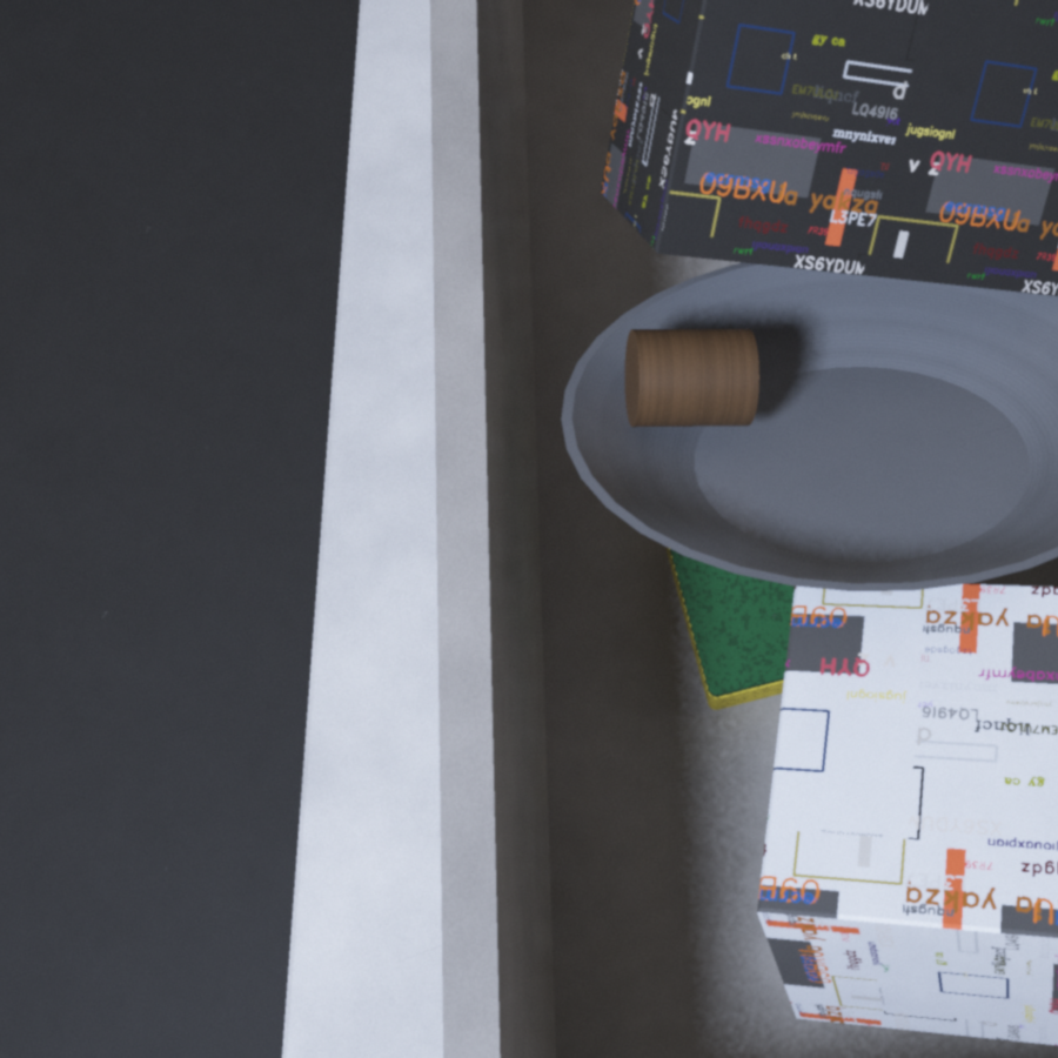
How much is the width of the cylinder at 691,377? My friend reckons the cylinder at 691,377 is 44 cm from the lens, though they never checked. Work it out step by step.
Depth ≈ 48.3 cm
Endpoints: (691, 329), (691, 426)
Span in the image = 426 − 329 = 97 px
Focal length ≈ 1720 px
Actual span = depth × span in the image / focal length = 48.3 × 97 / 1720 = 2.7 cm
